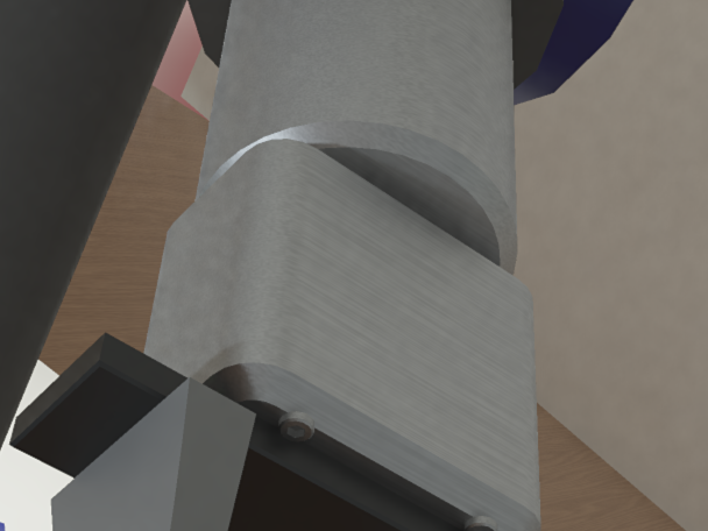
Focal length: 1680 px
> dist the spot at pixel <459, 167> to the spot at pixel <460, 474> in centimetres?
about 5.5 cm
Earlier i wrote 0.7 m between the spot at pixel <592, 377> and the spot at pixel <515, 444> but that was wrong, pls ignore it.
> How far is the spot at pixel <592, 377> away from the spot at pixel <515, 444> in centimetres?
about 398.8 cm
